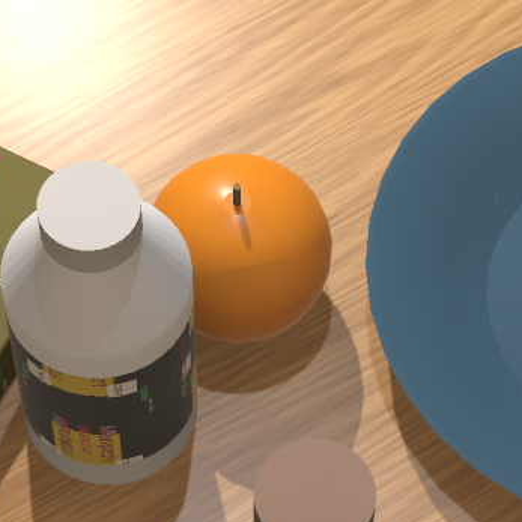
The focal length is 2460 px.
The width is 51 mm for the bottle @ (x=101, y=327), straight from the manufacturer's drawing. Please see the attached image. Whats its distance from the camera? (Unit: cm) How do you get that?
Actual size: about 5.1 cm (your figure)
Edge pixels: (8, 328), (192, 316)
Apparent size = sqrt((192 - 8)^2 + (328 - 316)^2) = 184 px
Distance = focal length * actual size / apparent size = 2460 * 5.1 / 184 = 68.2 cm
